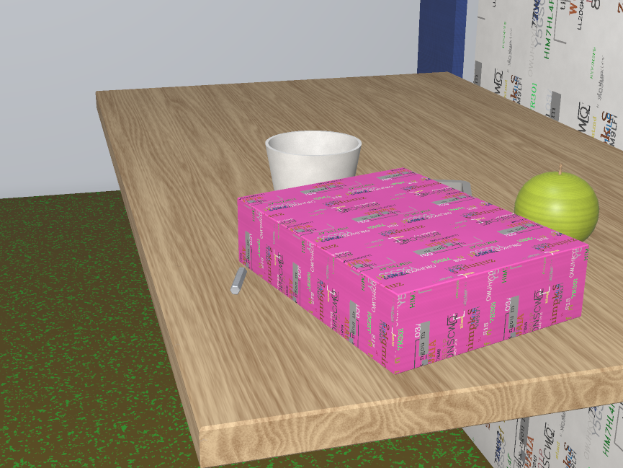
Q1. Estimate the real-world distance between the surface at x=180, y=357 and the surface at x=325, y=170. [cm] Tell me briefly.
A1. Around 26.4 centimeters, point to point.

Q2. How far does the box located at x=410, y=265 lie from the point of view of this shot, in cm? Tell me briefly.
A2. It's roughly 64.6 centimeters from the lens.

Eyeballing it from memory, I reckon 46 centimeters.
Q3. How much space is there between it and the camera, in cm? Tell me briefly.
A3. Around 64.6 centimeters.

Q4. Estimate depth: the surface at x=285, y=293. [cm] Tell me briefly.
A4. The depth is 73.8 centimeters.

